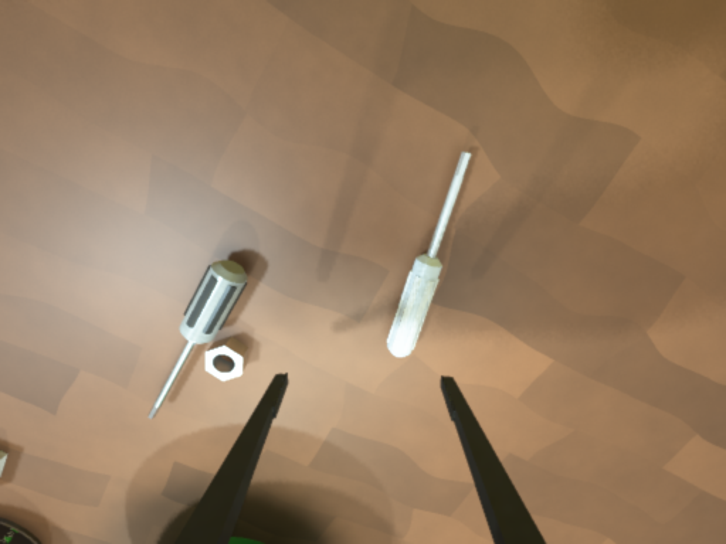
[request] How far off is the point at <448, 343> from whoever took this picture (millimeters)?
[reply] About 181 mm from the camera.
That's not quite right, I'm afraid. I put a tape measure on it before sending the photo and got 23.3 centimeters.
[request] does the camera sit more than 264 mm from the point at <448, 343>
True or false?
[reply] False.
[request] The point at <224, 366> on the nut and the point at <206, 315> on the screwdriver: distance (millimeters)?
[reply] I get 53 mm.
